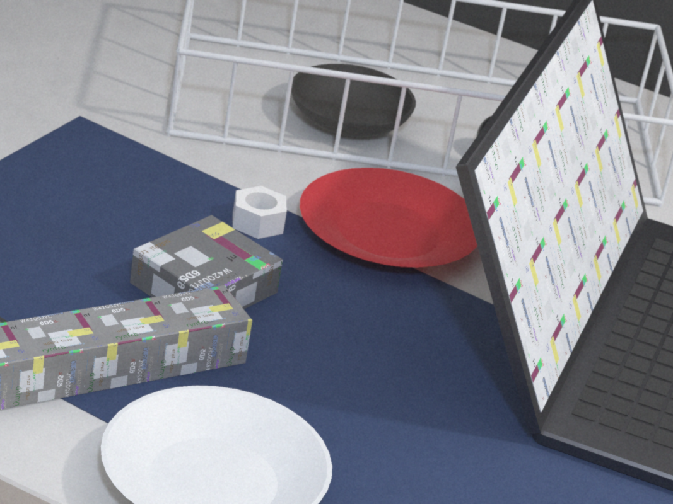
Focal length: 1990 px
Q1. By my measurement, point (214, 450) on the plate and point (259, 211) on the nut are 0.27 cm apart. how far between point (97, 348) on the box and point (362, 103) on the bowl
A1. 0.49 meters.

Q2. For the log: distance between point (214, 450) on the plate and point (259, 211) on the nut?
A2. About 0.27 meters, going by the photo. Is 0.27 cm a typo?

